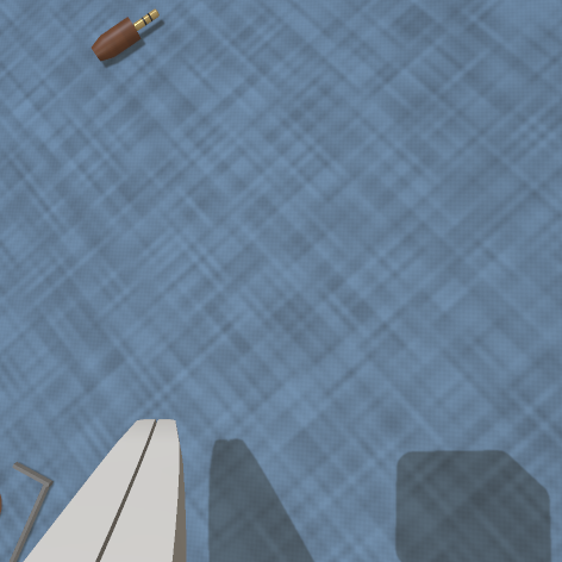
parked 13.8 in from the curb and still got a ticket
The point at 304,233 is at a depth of 6.9 in.
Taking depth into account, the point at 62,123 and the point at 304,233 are 5.4 in apart.
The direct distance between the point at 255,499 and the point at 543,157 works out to 7.4 in.
